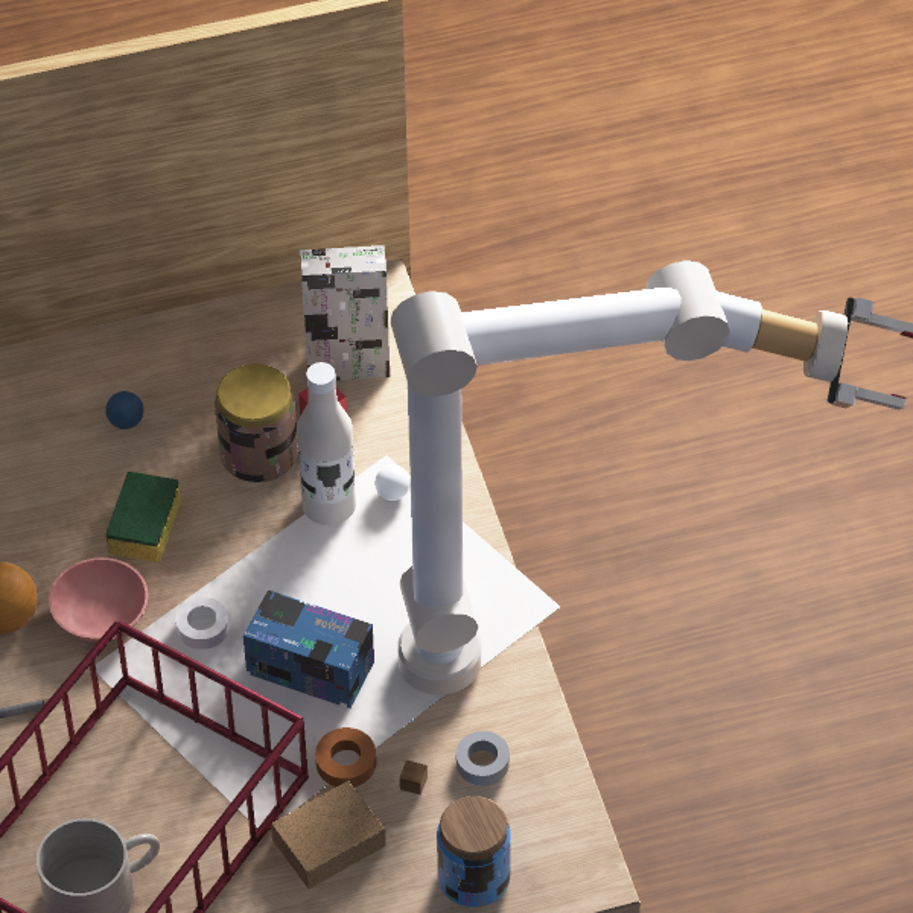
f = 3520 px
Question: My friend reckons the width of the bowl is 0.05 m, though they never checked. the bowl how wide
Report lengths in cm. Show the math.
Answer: Distance ~ 382.3 cm
Edge pixels: (54, 615), (142, 579)
Span in the image = sqrt((142 - 54)**2 + (615 - 579)**2) = 95 px
Real span = distance * span in the image / focal length = 382.3 * 95 / 3520 = 10.3 cm
